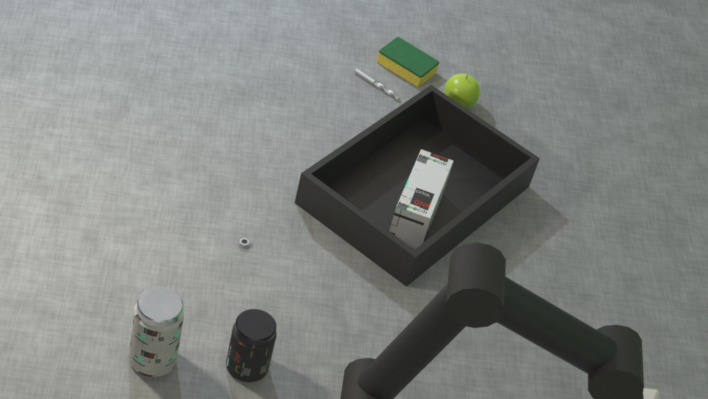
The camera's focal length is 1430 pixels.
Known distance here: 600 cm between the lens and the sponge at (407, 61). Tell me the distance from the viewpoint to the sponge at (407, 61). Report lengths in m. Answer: 6
